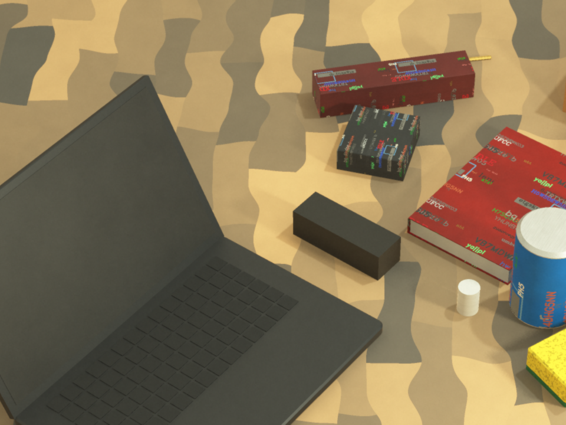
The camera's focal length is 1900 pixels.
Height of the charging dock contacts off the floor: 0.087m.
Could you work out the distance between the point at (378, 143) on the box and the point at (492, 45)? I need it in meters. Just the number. 0.26
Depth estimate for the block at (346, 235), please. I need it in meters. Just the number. 2.02
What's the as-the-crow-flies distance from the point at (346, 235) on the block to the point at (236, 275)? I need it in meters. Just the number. 0.12
